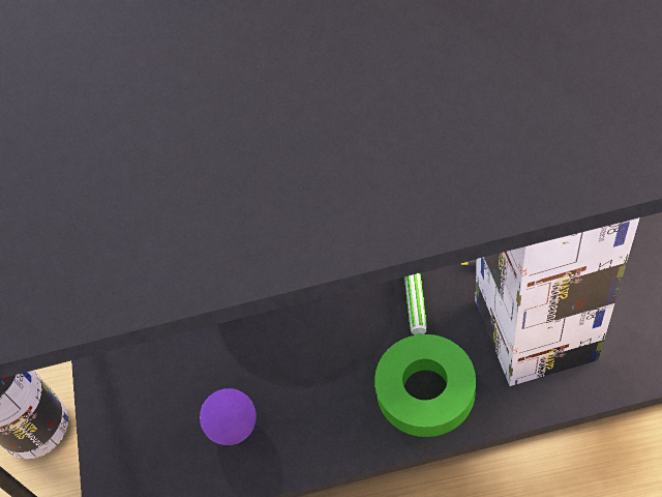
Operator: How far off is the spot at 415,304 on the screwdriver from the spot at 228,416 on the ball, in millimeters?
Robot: 165
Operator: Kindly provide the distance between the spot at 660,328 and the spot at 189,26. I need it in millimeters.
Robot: 401
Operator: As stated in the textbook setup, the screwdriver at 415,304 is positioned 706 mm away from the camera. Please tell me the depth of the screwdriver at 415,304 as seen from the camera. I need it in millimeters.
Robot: 706
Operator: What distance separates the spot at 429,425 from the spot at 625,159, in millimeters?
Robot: 266
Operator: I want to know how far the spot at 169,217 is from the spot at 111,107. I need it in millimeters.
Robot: 85
